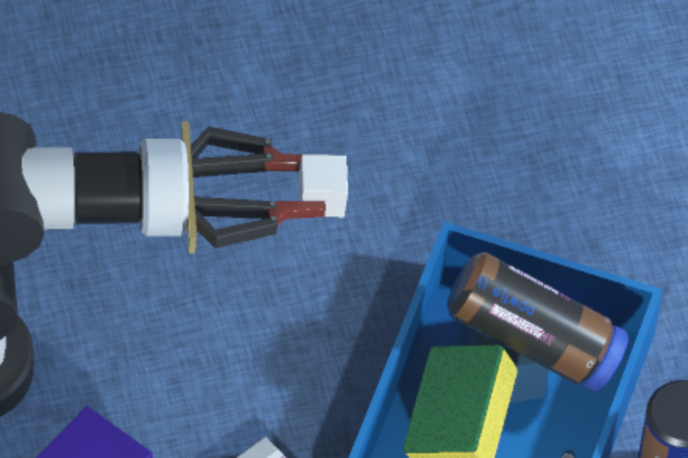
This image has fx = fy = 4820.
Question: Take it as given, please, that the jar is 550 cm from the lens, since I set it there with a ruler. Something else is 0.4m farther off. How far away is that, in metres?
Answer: 5.9

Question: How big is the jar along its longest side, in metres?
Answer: 0.21

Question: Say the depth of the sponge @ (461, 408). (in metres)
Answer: 5.48

